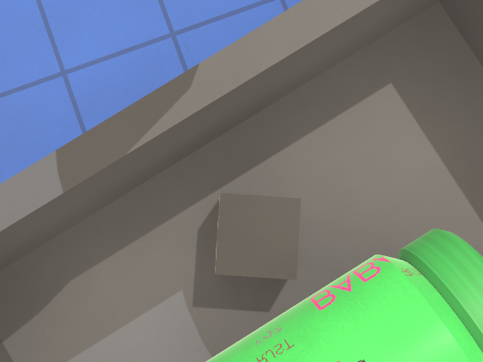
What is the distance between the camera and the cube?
248 mm

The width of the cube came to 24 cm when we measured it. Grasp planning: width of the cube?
I think there's been a mix-up: it looks like 24 mm, not 24 cm.

